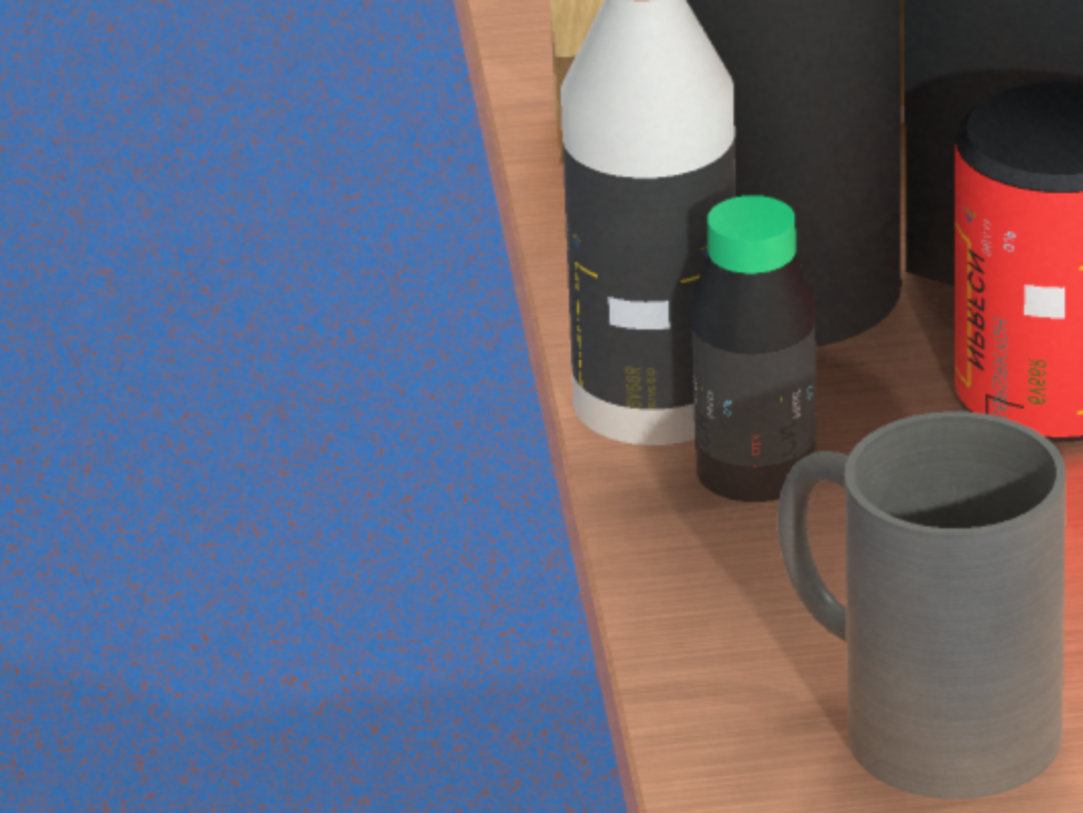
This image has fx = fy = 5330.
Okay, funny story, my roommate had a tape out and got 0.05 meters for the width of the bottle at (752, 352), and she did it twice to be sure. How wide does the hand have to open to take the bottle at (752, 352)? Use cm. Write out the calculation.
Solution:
True span ~ 5.0 cm (from the question)
Answer: 5.0 cm
